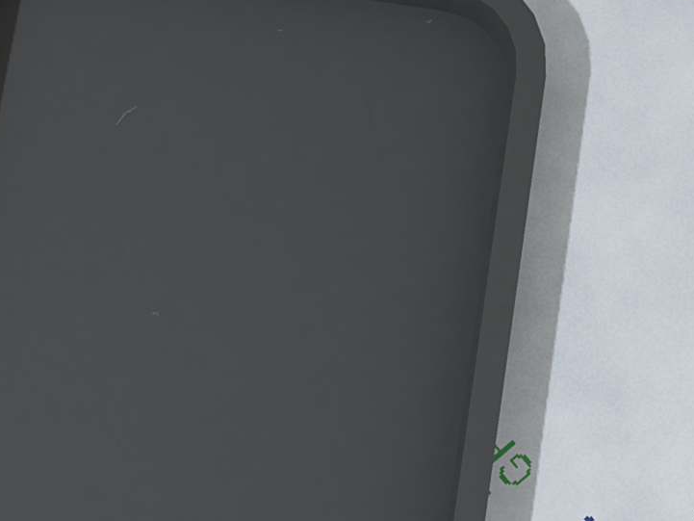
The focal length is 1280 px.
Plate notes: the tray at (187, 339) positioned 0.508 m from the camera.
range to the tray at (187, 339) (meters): 0.508
